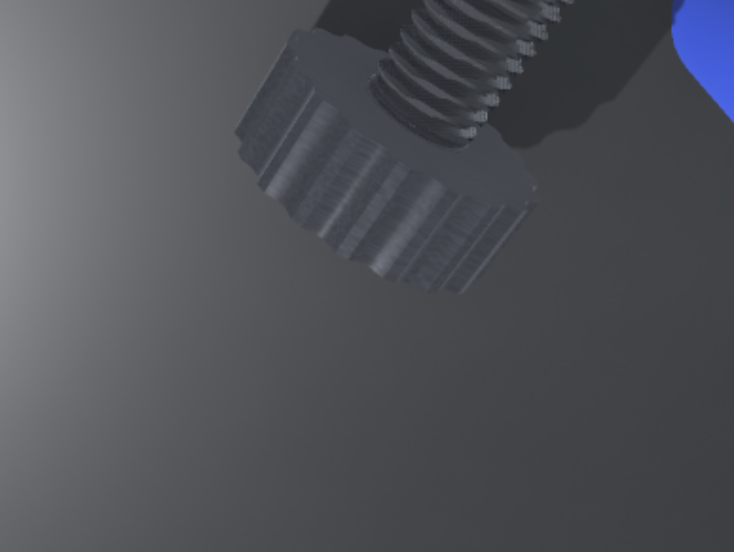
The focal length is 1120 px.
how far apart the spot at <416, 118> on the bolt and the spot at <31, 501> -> roughly 5.4 inches
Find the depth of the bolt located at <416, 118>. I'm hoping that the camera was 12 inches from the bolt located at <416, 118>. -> Roughly 6.8 inches.
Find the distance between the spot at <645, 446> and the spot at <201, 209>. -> It's about 4.5 inches.
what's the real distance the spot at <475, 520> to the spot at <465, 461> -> 0.7 inches
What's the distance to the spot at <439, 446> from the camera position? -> Around 9.8 inches.
